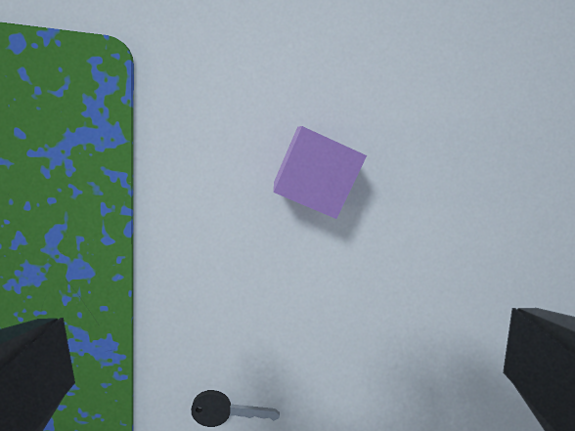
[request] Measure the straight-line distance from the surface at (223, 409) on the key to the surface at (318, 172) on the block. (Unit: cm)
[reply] That's roughly 15 centimetres.
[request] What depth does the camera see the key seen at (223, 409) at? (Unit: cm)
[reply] About 20.3 centimetres.
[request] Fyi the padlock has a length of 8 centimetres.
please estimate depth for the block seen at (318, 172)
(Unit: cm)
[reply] Approximately 14.7 centimetres.
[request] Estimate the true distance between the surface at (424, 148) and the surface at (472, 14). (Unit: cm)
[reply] About 6.3 centimetres, straight-line.
